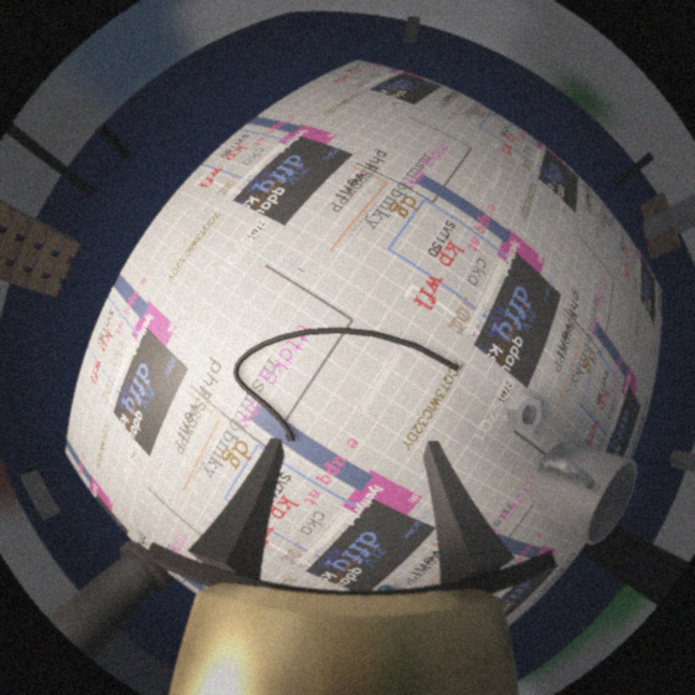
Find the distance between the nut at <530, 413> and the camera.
roughly 7.7in

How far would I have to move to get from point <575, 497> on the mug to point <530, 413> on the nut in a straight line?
roughly 3.9in

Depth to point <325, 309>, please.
roughly 8.3in

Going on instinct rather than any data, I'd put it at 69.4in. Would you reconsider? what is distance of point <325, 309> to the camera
roughly 8.3in

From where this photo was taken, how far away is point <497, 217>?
roughly 8.6in

